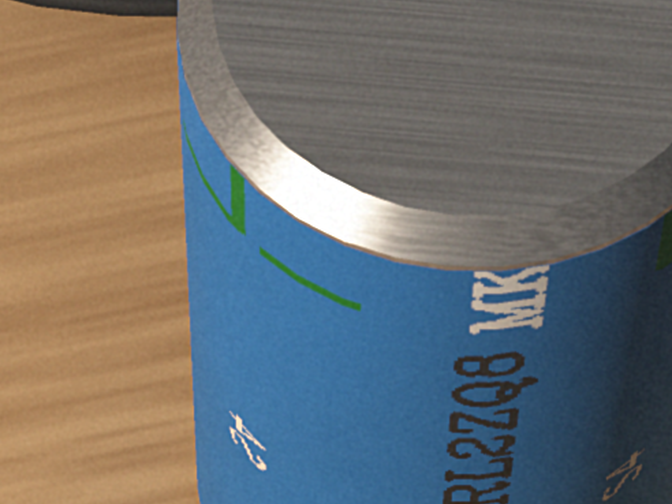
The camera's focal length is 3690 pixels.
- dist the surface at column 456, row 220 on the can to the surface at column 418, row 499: 6 centimetres.
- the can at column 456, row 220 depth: 39.7 centimetres.
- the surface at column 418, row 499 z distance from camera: 44.7 centimetres.
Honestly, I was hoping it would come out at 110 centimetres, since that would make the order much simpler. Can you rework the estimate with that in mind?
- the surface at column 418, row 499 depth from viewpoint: 44.7 centimetres.
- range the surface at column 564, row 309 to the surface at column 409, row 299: 1.8 centimetres.
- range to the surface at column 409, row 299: 40.6 centimetres.
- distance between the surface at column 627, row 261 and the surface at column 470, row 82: 2.6 centimetres.
